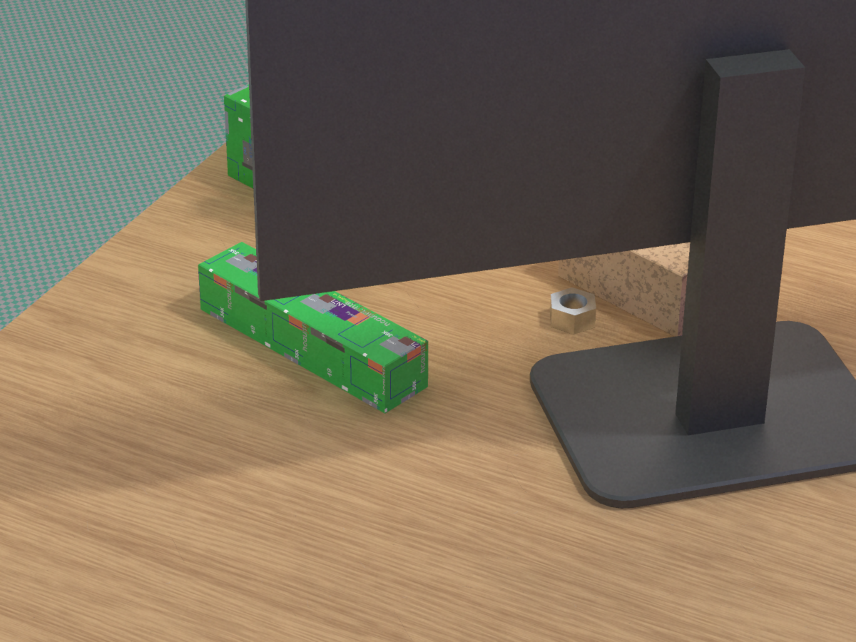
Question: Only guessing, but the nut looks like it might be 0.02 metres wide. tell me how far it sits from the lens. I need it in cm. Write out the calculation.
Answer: Actual span ≈ 3.3 cm
Edge pixels: (550, 311), (595, 311)
Span in pixels = 595 − 550 = 45 px
Focal length ≈ 2210 px
Distance from the camera = focal length × actual span / span in pixels = 2210 × 3.3 / 45 = 162.1 cm
